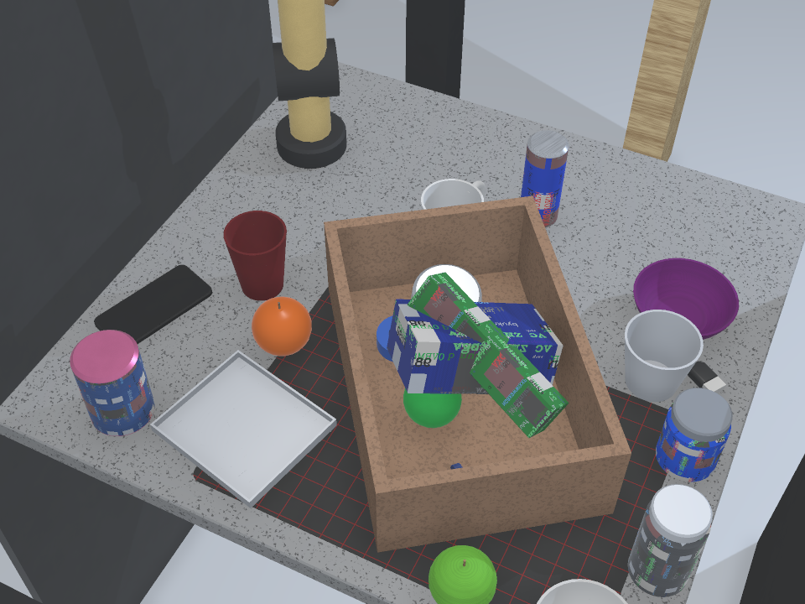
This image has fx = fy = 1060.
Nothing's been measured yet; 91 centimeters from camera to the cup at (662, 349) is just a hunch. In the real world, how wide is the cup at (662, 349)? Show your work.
Depth ≈ 120.9 cm
Opposite edges: (625, 355), (699, 355)
Size in pixels = 699 - 625 = 74 px
Real size = depth × size in pixels / focal length = 120.9 × 74 / 1060 = 8.4 cm
